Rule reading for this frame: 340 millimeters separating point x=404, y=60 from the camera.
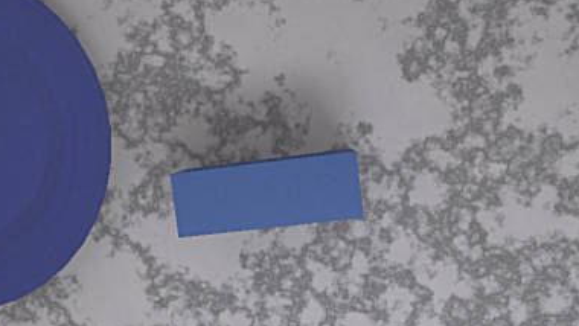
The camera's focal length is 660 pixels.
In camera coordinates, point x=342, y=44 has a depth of 341 millimeters.
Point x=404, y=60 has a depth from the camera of 340 millimeters.
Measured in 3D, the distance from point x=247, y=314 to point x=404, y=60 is 155 millimeters.
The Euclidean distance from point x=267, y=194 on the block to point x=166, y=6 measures 117 millimeters.
